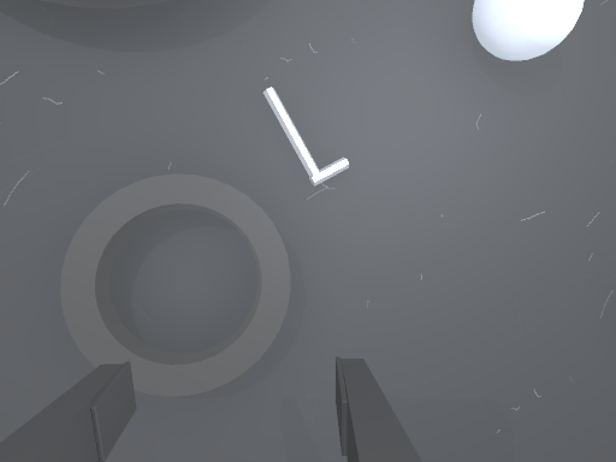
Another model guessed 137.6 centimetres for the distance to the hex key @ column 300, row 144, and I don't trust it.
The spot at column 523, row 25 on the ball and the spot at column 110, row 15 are 22.1 centimetres apart.
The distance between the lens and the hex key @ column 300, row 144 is 23 centimetres.
